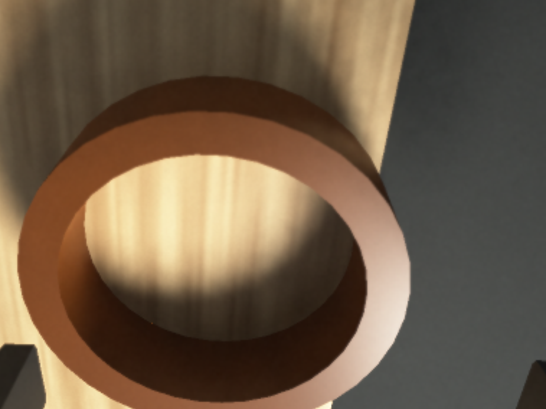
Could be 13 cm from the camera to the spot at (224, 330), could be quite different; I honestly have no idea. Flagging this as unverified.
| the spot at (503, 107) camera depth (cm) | 14.5 |
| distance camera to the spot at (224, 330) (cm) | 17.9 |
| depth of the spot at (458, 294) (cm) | 17.5 |
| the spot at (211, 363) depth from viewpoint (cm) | 17.2 |
